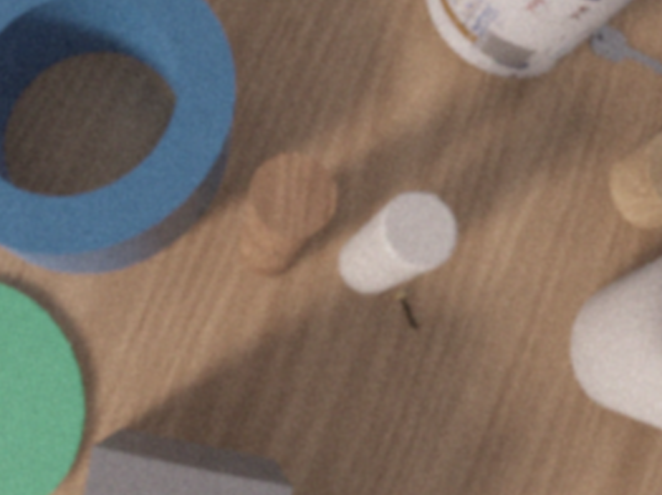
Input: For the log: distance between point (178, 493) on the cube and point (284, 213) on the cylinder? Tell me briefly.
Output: ~3 in
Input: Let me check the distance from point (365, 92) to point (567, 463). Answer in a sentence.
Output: It comes to 7 in.
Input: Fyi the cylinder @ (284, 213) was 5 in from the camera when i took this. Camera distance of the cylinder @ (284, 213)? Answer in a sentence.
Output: No need to estimate: it's 5 in.
